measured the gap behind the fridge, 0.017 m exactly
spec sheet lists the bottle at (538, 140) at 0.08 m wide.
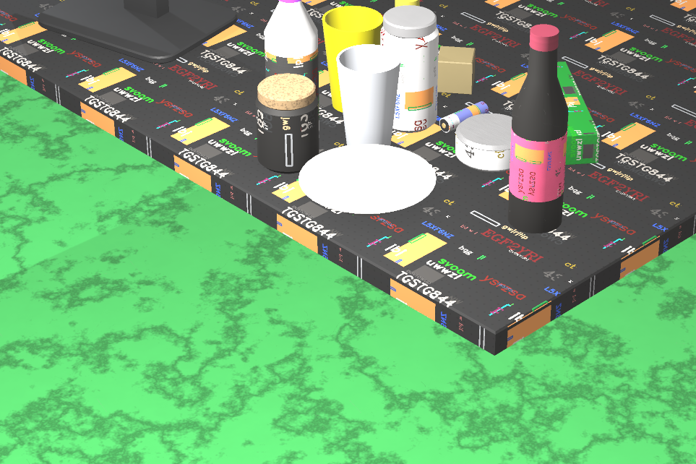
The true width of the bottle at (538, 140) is 0.08 m.
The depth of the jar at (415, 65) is 2.97 m.
